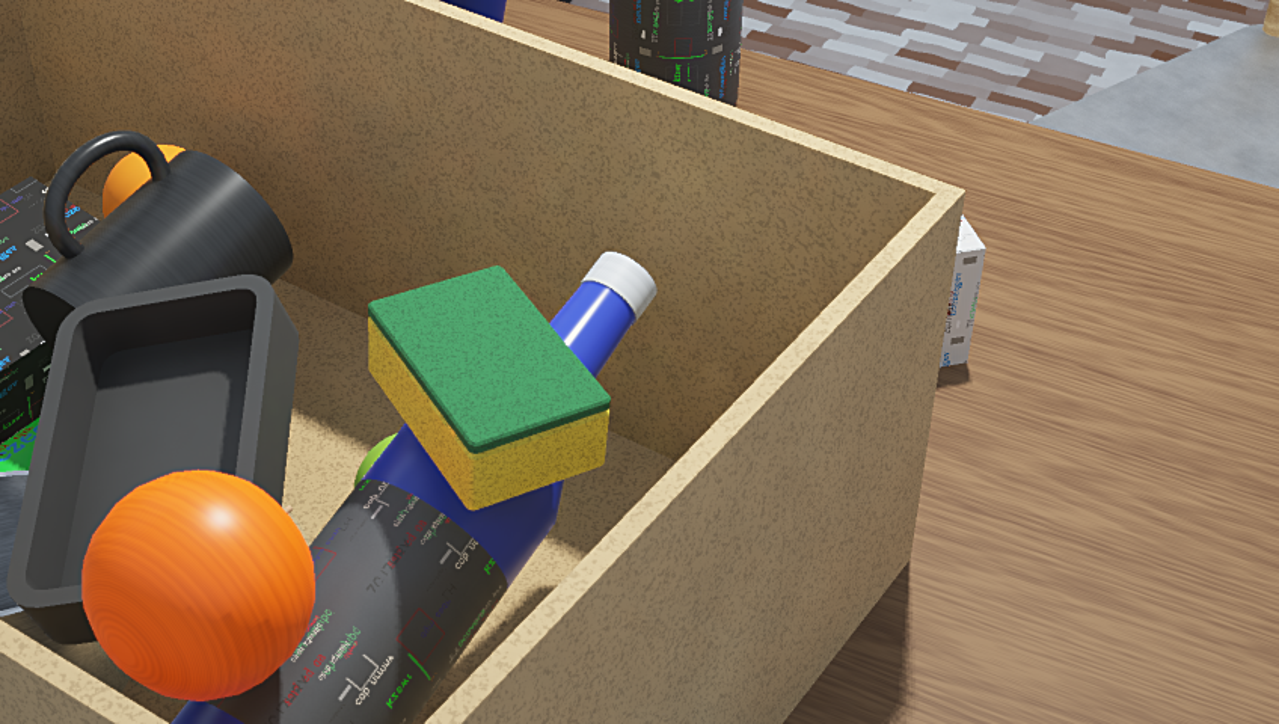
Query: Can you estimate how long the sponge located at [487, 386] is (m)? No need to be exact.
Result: 0.1 m
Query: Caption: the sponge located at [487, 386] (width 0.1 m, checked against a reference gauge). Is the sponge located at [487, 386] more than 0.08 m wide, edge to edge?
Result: yes
